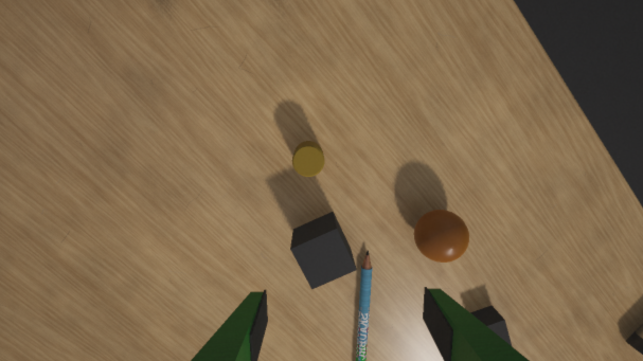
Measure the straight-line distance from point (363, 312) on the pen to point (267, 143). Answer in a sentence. Point (363, 312) on the pen and point (267, 143) are 6.9 in apart.
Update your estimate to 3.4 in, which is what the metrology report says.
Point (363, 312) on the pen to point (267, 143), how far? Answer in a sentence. Point (363, 312) on the pen and point (267, 143) are 3.4 in apart.
